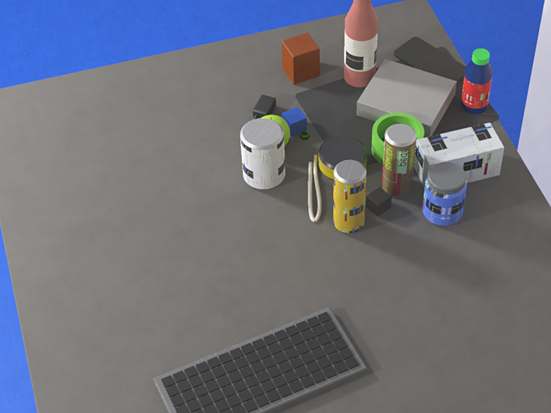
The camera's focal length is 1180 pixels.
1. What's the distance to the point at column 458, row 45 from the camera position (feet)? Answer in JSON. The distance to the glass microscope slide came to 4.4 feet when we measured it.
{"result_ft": 11.8}
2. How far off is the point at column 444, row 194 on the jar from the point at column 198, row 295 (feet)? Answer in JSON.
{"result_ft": 1.4}
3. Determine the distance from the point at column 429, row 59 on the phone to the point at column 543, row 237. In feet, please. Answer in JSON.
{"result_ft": 1.5}
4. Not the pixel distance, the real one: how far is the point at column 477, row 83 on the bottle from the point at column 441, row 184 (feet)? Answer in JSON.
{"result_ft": 0.9}
